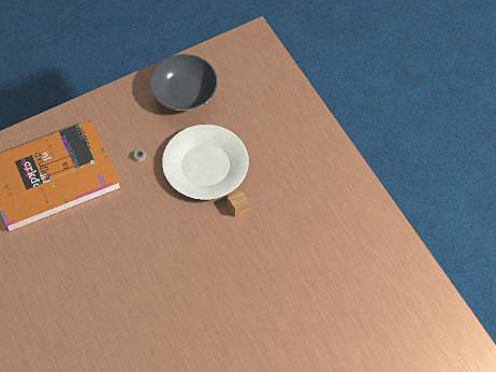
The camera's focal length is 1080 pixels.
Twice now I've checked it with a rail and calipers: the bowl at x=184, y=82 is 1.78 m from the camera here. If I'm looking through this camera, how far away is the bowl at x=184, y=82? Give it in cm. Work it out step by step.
Distance = 178.0 cm (given)
Answer: 178.0 cm
